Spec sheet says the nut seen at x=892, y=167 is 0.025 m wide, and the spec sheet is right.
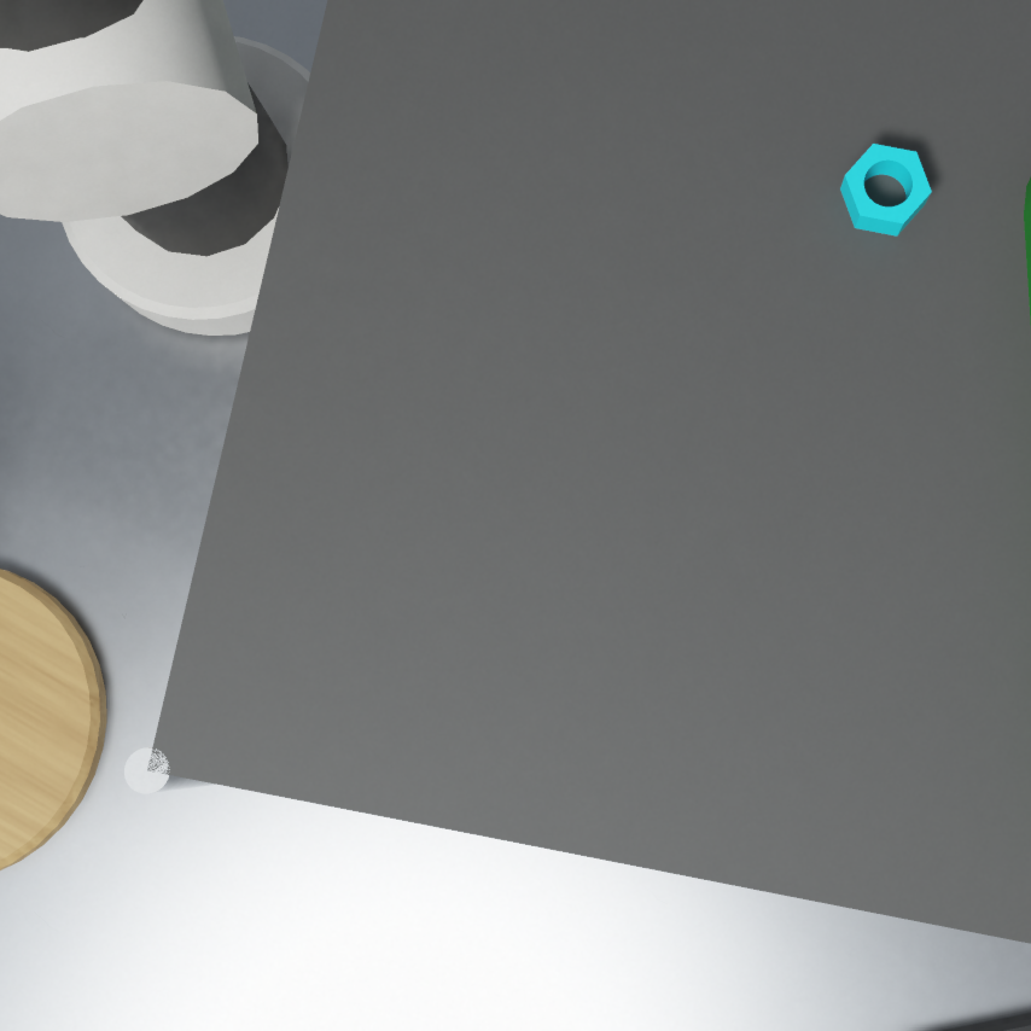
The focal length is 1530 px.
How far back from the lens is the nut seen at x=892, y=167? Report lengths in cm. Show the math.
Actual span ≈ 2.5 cm (your figure)
Opposite edges: (854, 224), (917, 153)
Apparent span = sqrt((917 - 854)^2 + (224 - 153)^2) = 95 px
Depth = focal length * actual span / apparent span = 1530 * 2.5 / 95 = 40.3 cm
